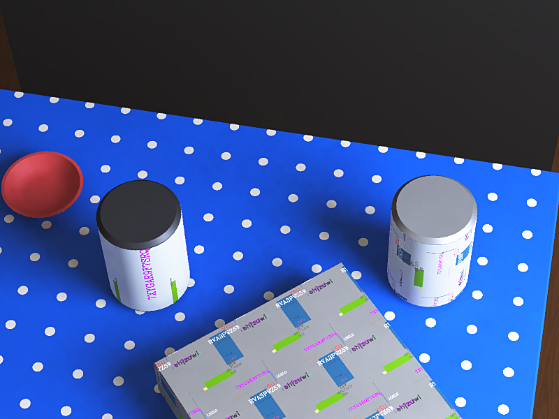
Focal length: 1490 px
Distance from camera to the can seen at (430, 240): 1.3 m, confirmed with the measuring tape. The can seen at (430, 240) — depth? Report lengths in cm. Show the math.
Distance ≈ 130.0 cm (your figure)
So the depth is 130.0 cm.
